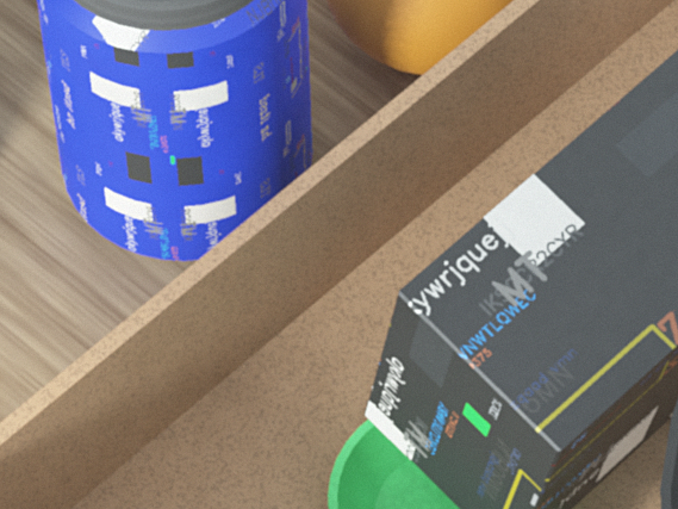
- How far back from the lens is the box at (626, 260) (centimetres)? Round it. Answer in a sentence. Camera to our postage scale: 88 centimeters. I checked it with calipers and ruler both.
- The box at (626, 260) sits about 112 centimeters away.
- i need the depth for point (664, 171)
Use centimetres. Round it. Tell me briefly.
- 113 centimeters, roughly.
